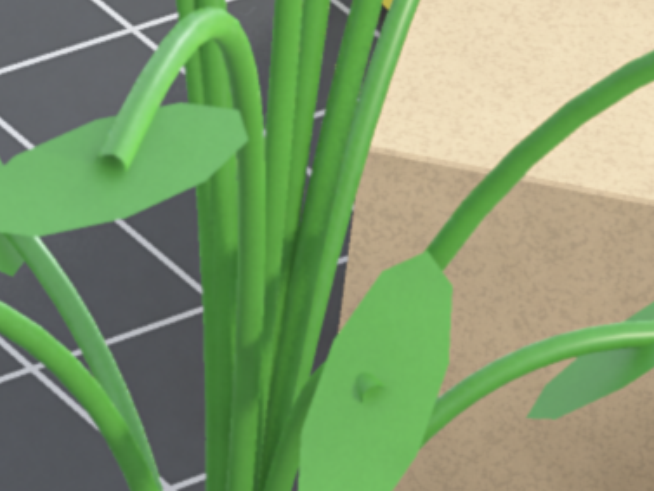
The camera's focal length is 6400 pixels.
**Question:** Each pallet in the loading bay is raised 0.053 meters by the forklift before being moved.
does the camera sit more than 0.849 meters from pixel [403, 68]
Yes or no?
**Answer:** Yes

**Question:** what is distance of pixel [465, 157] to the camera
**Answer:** Approx. 1.225 meters

